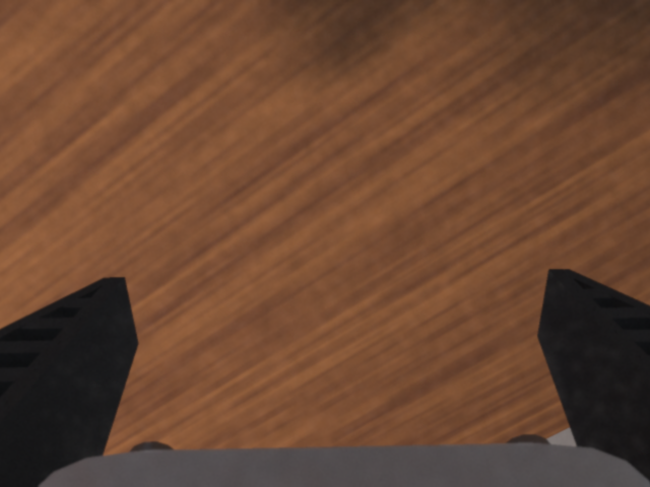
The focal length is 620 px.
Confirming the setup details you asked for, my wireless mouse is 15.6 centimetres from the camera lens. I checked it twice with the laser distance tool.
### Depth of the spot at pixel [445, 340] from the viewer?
23.3 centimetres.

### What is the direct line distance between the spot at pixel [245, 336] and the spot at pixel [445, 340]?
7.4 centimetres.

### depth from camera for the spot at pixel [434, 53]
18.3 centimetres.

